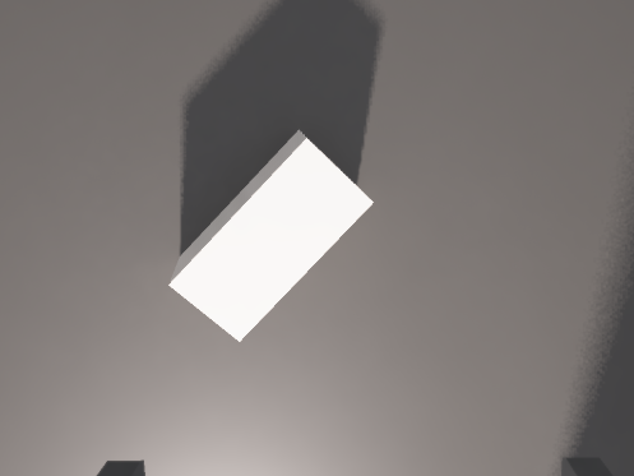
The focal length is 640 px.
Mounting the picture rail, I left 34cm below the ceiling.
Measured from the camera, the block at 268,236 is 32cm away.
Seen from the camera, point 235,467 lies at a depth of 40cm.
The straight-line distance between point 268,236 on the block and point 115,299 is 11cm.
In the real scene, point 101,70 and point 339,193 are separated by 14cm, point to point.
